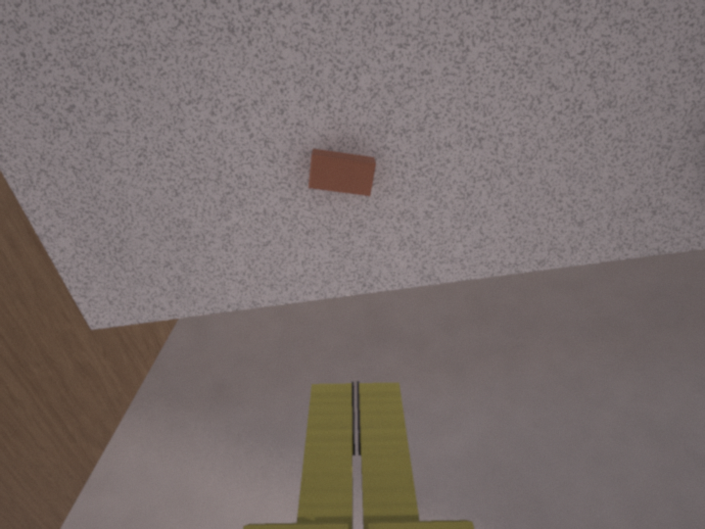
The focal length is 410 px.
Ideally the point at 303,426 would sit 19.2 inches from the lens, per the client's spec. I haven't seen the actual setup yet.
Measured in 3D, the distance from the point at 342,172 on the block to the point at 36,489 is 102.3 inches.
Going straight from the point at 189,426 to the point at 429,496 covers 12.1 inches.
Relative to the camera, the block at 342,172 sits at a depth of 15.2 inches.
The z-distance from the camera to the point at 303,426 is 19.7 inches.
